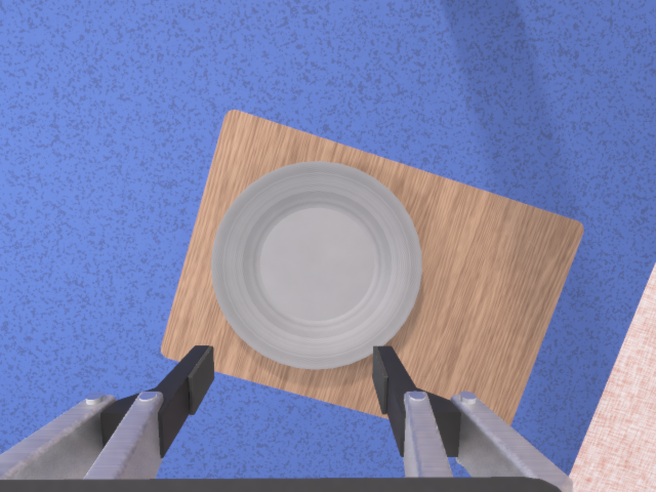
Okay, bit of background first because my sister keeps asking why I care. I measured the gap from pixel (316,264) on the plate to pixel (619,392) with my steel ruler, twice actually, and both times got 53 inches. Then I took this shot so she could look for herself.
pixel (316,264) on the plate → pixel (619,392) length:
53 inches
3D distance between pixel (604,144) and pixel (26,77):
23.4 inches
